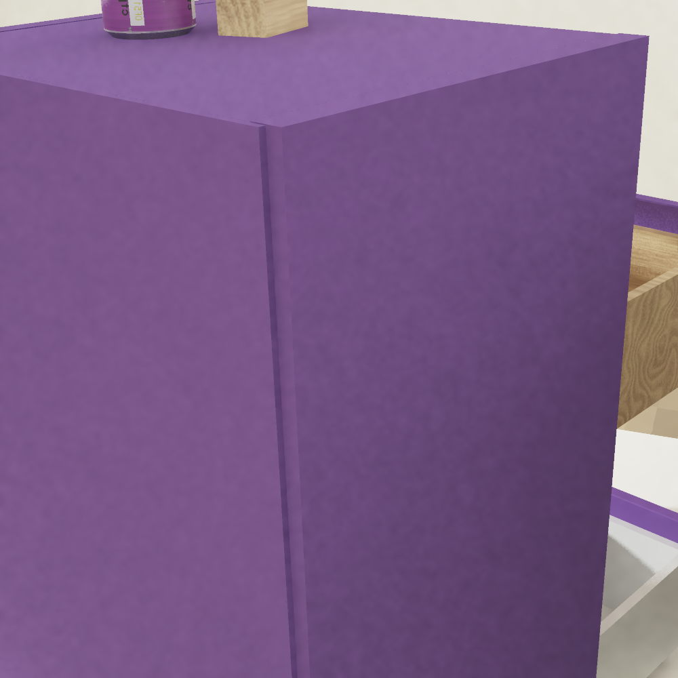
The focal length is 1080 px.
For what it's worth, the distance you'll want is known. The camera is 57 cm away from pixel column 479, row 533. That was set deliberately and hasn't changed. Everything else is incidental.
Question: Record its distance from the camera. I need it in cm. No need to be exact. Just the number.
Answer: 57

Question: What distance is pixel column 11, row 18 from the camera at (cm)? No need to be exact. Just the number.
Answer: 399

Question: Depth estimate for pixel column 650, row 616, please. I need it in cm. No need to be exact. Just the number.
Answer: 85

